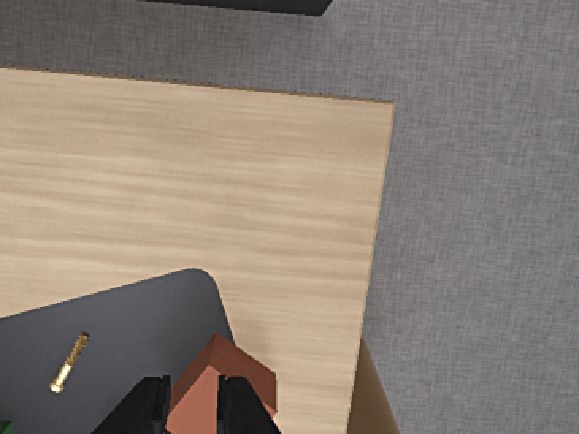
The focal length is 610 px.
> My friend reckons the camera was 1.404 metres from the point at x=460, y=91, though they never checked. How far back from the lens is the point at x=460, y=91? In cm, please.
117.9
